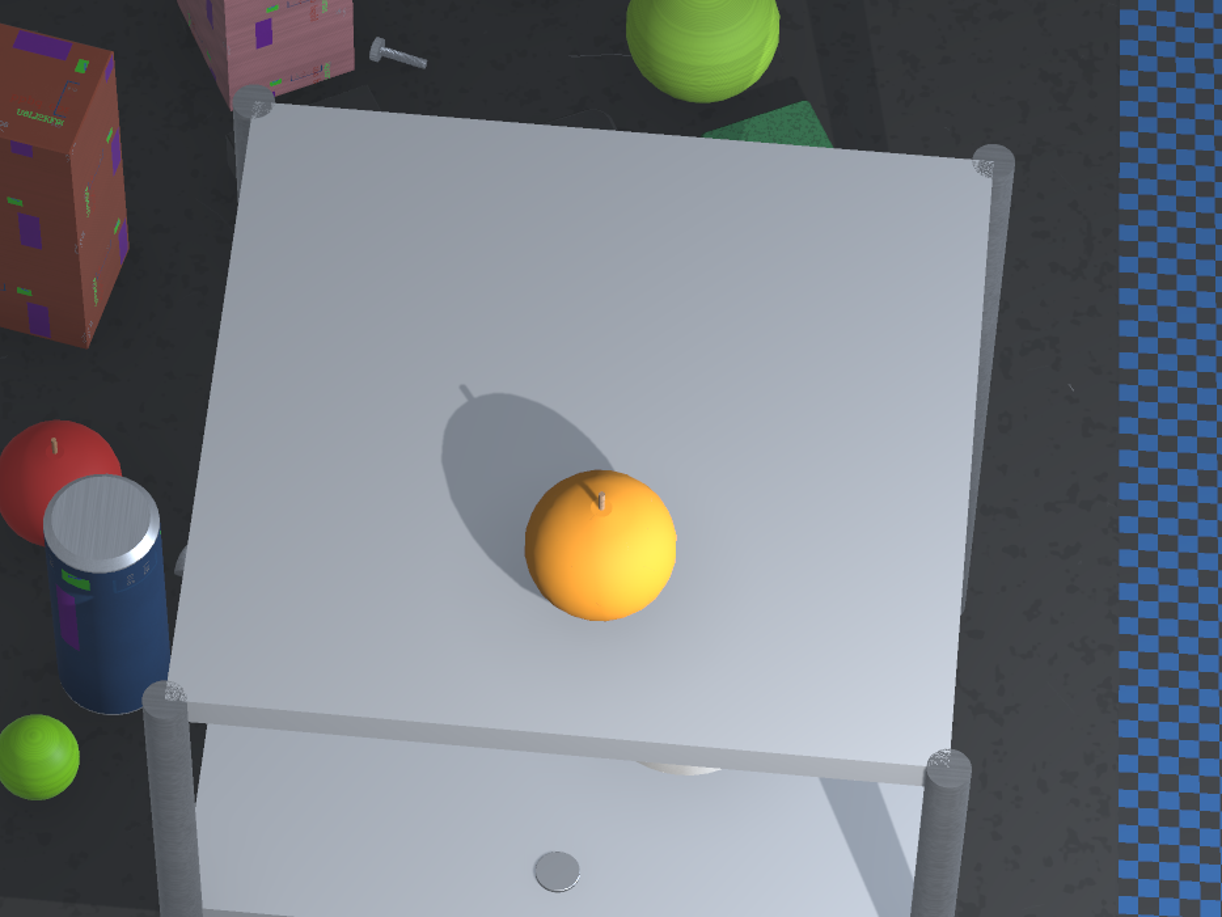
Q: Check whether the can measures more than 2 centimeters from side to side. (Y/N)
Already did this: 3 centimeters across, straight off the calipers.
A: Y
